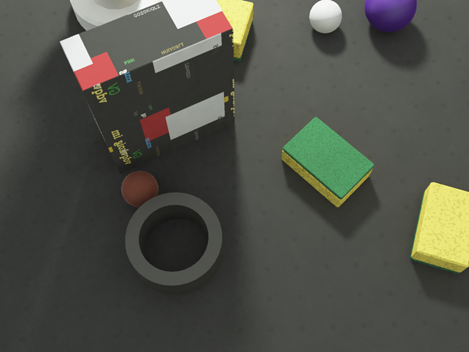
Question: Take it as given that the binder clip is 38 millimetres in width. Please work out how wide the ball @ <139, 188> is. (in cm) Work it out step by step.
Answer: Depth: about 69.6 cm
Edges: (123, 197), (154, 177)
Size in the image = sqrt((154 - 123)^2 + (197 - 177)^2) = 37 px
Focal length: about 600 px
Actual size = depth * size in the image / focal length = 69.6 * 37 / 600 = 4.3 cm
